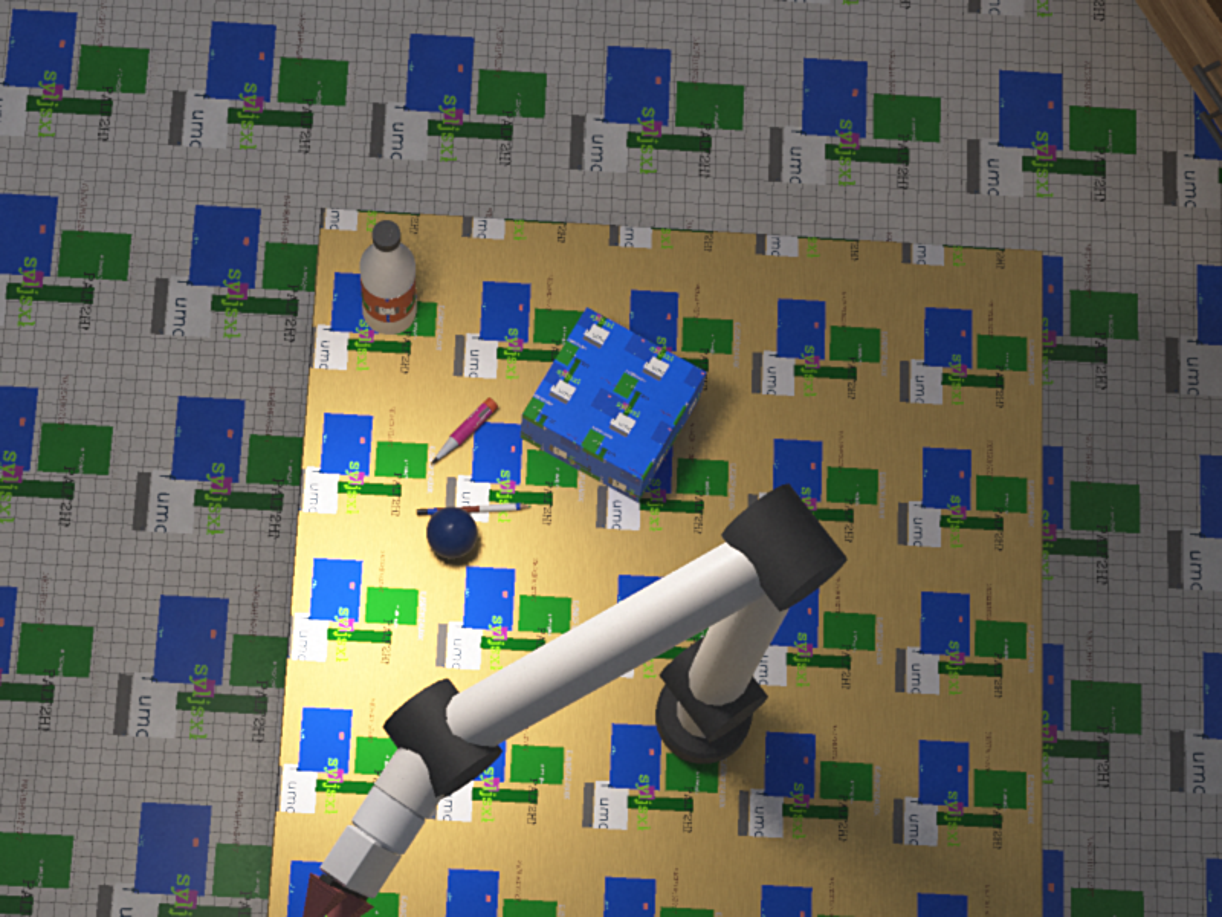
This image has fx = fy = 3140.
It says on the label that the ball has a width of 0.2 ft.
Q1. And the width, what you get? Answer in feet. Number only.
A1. 0.2

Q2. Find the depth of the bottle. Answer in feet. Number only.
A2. 12.4

